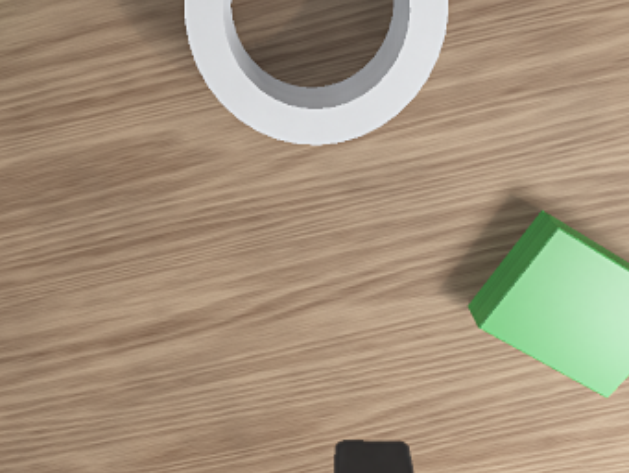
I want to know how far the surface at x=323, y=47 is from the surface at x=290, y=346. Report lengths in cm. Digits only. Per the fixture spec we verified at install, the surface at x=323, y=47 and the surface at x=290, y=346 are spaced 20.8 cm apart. 20.8
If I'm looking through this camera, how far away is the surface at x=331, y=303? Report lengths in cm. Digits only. 51
